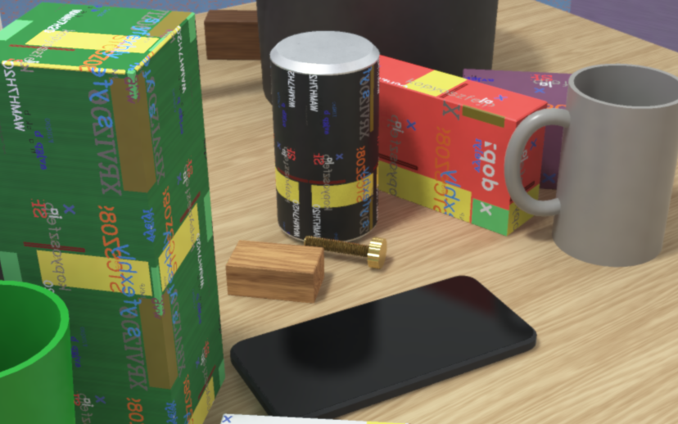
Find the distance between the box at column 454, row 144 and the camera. 0.675 metres.
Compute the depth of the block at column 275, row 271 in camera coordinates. 0.605 metres.
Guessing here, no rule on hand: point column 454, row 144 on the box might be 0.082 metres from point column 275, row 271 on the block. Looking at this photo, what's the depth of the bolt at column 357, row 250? 0.643 metres.
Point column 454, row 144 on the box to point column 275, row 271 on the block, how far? 0.152 metres.
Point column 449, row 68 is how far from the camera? 0.81 metres.
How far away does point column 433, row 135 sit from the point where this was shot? 0.683 metres.
